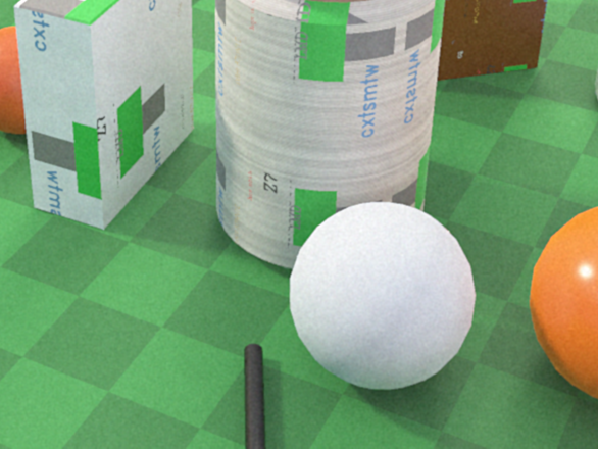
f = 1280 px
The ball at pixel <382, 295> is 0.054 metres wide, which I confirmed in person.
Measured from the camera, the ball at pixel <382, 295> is 0.363 metres away.
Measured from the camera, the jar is 0.388 metres away.
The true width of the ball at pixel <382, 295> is 0.054 metres.
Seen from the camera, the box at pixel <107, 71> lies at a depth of 0.434 metres.
